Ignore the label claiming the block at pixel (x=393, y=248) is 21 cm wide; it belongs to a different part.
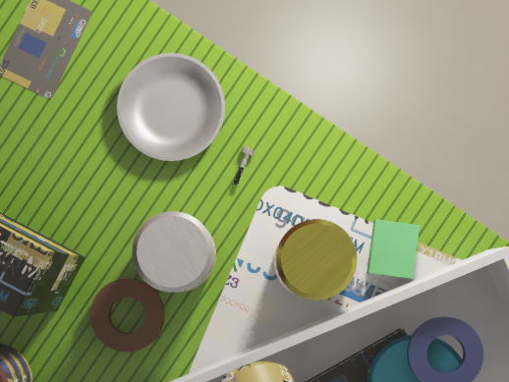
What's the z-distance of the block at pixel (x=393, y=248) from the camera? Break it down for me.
Actual size ~ 3.9 cm
Endpoints: (371, 246), (416, 252)
Size in pixels = sqrt((416 - 371)**2 + (252 - 246)**2) = 45 px
Focal length ~ 1750 px
Distance = focal length * actual size / size in pixels = 1750 * 3.9 / 45 = 151.7 cm
